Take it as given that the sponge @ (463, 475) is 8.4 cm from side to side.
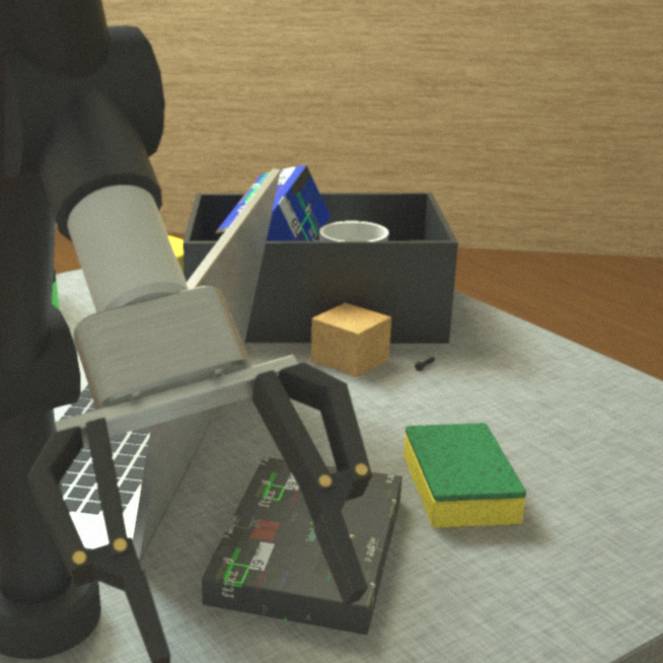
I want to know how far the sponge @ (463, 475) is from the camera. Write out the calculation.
Real size ≈ 8.4 cm (as stated)
Endpoints: (411, 477), (515, 472)
Size in pixels = sqrt((515 - 411)^2 + (477 - 472)^2) = 104 px
Focal length ≈ 960 px
Depth = focal length * real size / size in pixels = 960 * 8.4 / 104 = 77.5 cm
